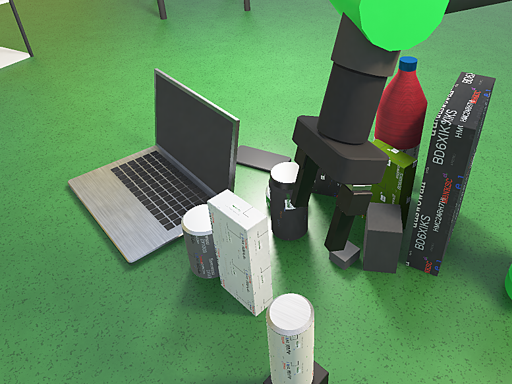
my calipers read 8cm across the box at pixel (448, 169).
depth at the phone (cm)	127
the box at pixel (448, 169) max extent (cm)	43
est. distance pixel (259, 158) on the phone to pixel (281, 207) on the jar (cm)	35
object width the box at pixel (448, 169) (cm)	8
